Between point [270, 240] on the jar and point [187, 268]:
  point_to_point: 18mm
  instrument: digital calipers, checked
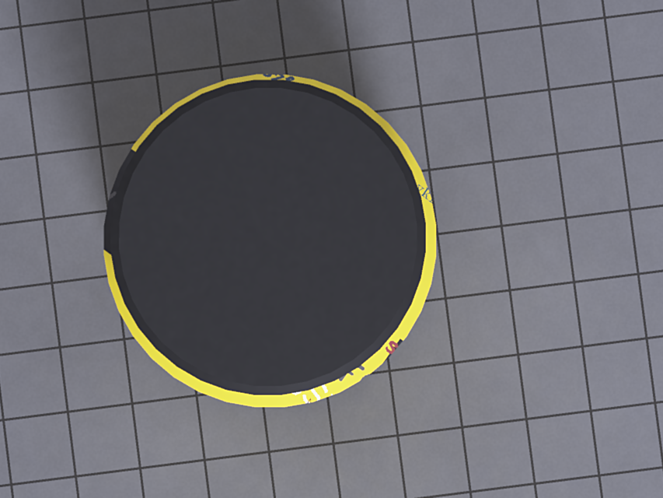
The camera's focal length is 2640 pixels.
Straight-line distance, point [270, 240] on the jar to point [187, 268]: 18mm.
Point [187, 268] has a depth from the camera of 547mm.
